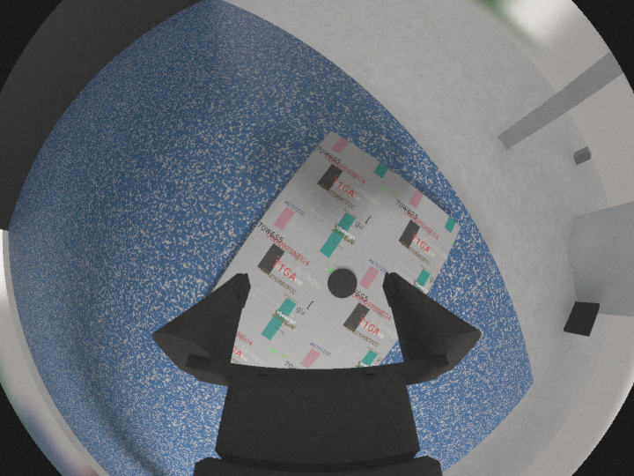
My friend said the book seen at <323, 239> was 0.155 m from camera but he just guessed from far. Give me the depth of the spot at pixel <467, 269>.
0.211 m
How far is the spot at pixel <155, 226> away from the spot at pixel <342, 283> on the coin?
0.217 m
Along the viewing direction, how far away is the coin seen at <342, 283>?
0.182 m
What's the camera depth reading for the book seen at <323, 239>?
0.188 m
